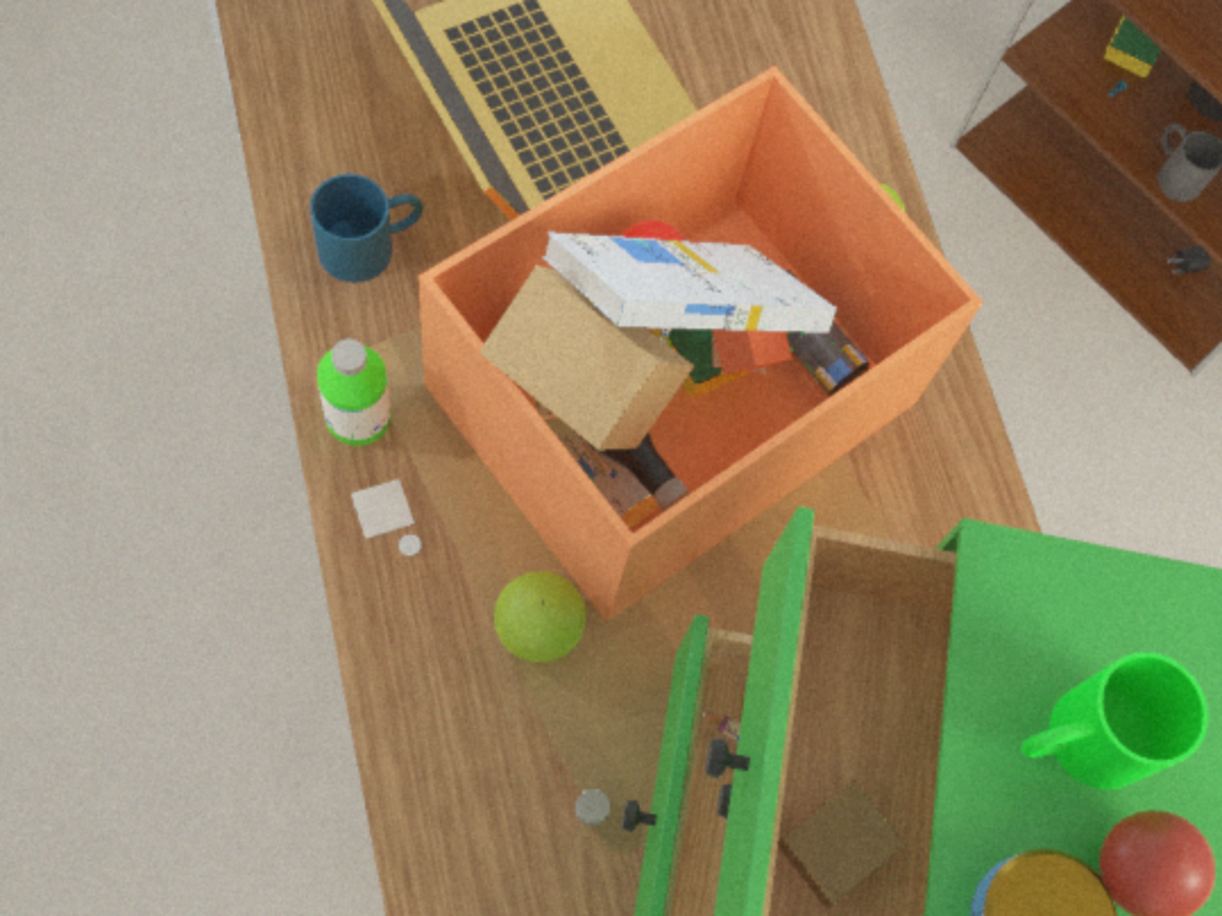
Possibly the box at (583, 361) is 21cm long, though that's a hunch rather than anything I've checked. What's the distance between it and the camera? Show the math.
Real size ~ 15.5 cm
Edges: (508, 308), (658, 414)
Size in the image = sqrt((658 - 508)**2 + (414 - 308)**2) = 184 px
Focal length ~ 1510 px
Distance = focal length * real size / size in the image = 1510 * 15.5 / 184 = 127.2 cm
